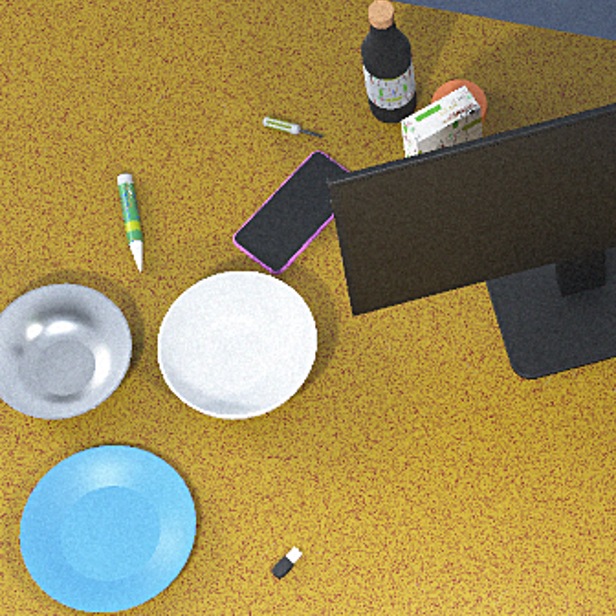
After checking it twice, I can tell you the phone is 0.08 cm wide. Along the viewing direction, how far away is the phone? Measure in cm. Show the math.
0.08 cm can't be right, so I'll go by the picture.
Actual size ~ 7.5 cm
Opposite edges: (275, 193), (318, 233)
Size in pixels = sqrt((318 - 275)**2 + (233 - 193)**2) = 59 px
Focal length ~ 2770 px
Depth = focal length * actual size / size in pixels = 2770 * 7.5 / 59 = 352.1 cm
